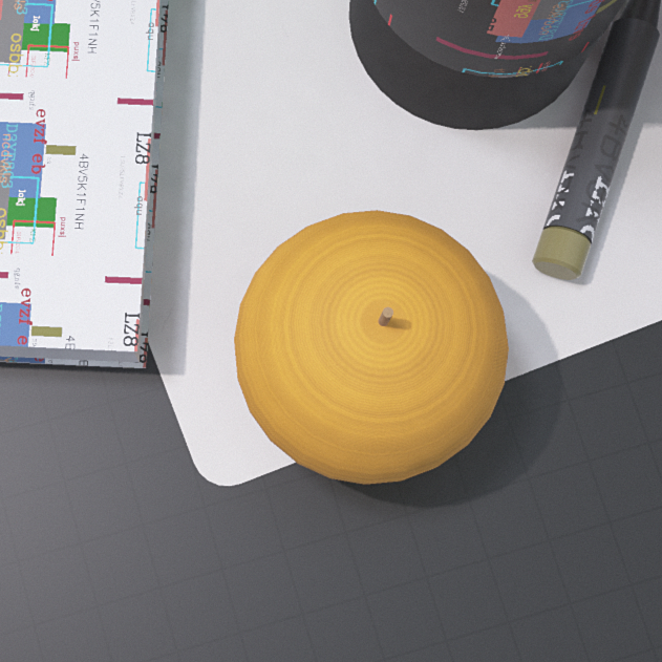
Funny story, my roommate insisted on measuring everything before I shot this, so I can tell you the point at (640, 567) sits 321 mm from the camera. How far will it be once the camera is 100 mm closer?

221 mm

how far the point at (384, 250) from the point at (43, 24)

116 mm

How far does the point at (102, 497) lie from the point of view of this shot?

315 mm

